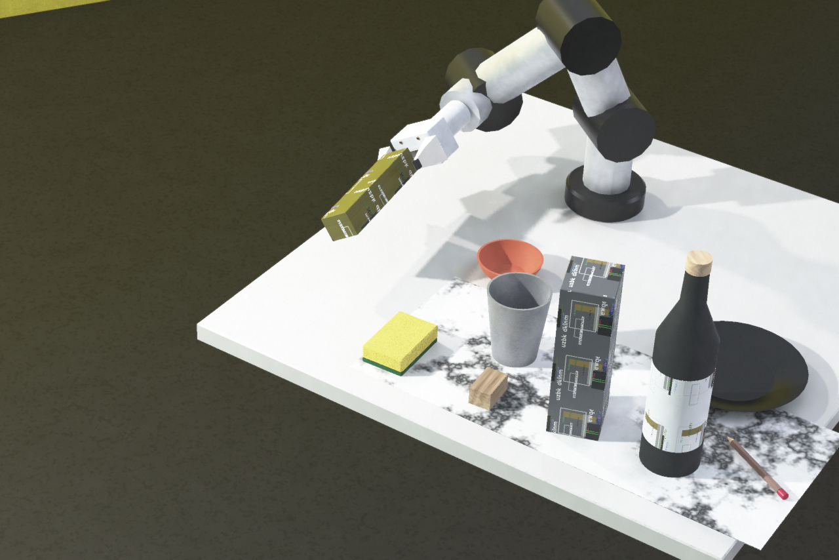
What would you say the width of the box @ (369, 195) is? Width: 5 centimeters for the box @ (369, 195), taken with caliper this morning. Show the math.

True size: about 5.0 cm (your figure)
No estimate is needed, so the answer is 5.0 cm.
